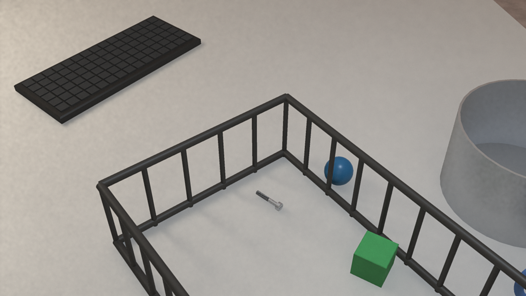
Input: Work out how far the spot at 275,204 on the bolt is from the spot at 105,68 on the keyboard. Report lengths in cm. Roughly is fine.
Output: 41
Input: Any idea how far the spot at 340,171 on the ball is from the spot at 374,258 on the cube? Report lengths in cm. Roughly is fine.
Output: 15
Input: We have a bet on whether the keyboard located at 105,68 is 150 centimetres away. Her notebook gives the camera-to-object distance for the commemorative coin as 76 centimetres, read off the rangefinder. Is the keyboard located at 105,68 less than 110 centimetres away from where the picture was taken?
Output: yes
